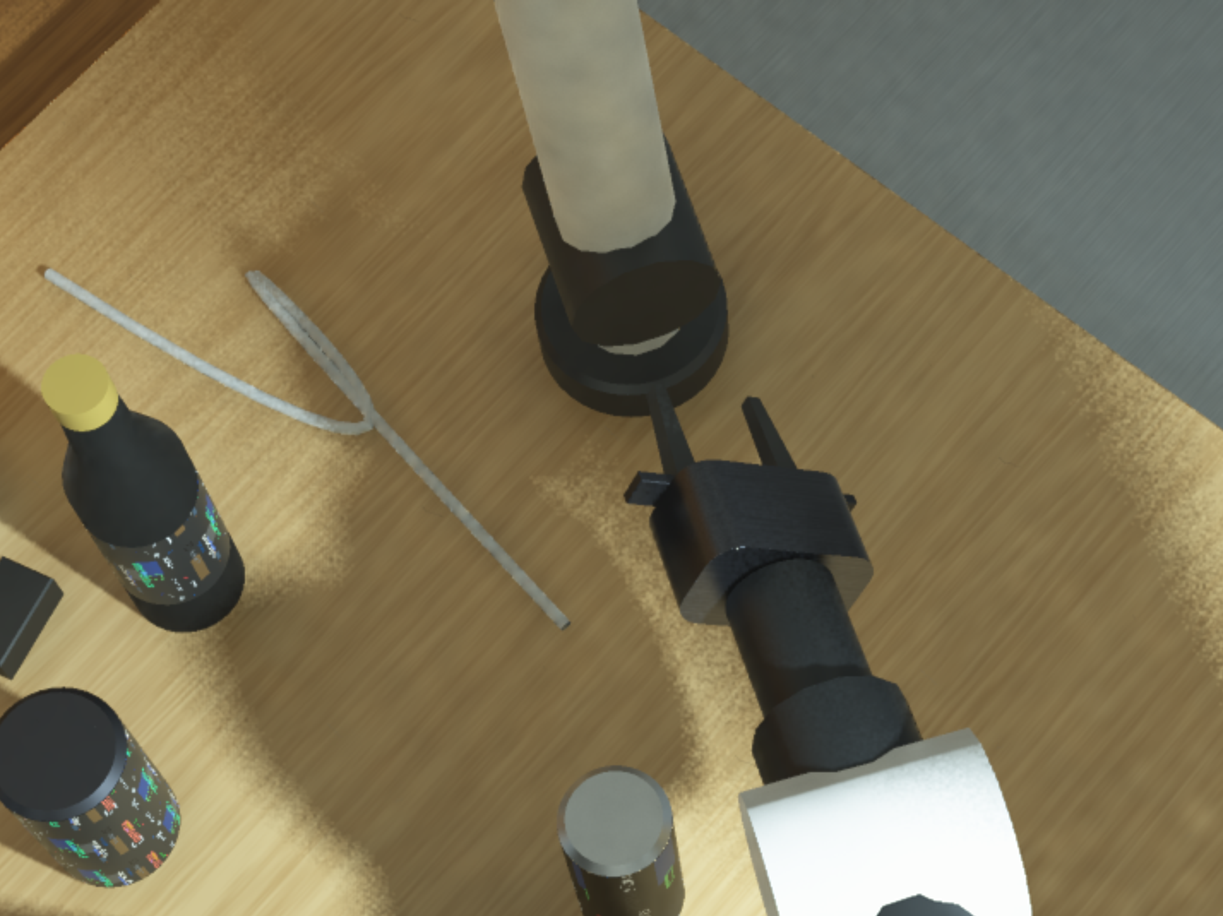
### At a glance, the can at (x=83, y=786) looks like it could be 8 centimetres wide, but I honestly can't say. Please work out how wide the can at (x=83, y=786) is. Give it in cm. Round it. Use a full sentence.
The can at (x=83, y=786) measures 6 centimetres across.

